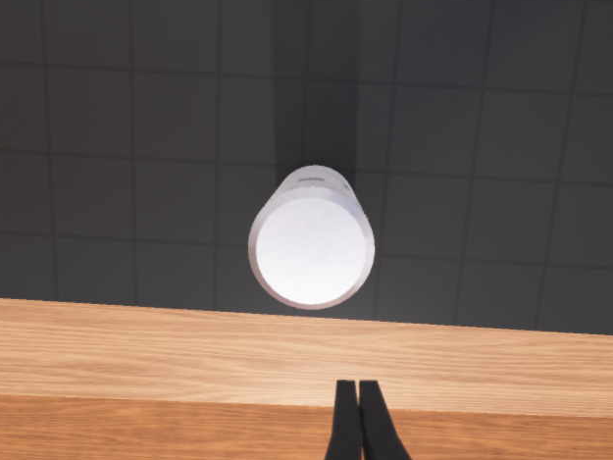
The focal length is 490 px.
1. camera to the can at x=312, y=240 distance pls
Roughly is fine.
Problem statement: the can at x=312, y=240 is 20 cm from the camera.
20 cm
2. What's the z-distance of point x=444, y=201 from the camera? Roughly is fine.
33 cm
